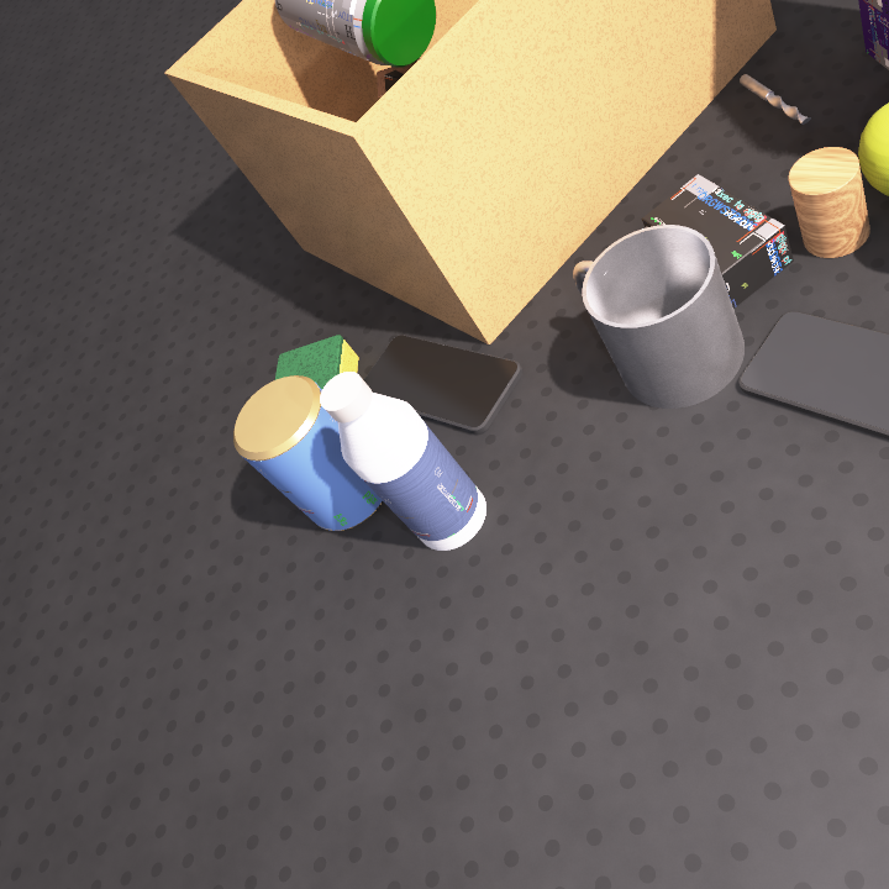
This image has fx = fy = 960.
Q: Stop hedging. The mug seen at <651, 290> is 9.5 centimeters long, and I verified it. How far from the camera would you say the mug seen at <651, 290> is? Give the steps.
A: Actual span ~ 9.5 cm (your figure)
Edge pixels: (627, 235), (709, 398)
Span in the image = sqrt((709 - 627)**2 + (398 - 235)**2) = 182 px
Distance from the camera = focal length * actual span / span in the image = 960 * 9.5 / 182 = 50.1 cm
